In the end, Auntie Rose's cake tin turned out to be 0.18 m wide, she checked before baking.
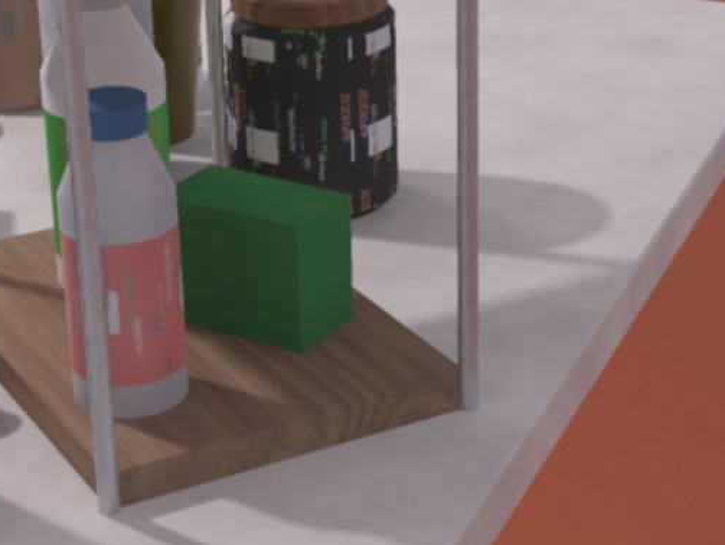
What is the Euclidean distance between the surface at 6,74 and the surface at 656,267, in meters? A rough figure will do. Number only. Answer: 0.42
